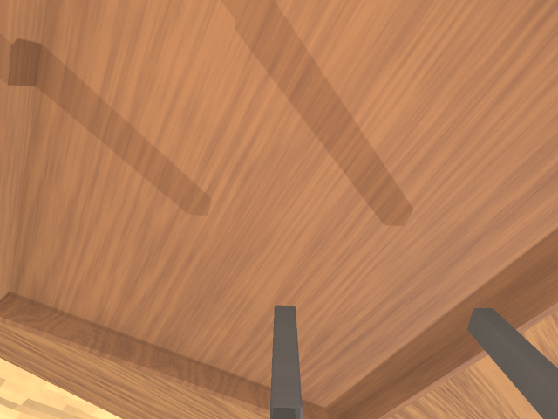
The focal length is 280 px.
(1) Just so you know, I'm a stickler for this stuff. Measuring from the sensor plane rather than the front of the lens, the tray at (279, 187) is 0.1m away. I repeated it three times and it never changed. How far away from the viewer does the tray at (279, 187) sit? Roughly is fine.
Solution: 0.1m
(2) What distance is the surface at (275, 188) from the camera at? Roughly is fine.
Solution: 0.1m
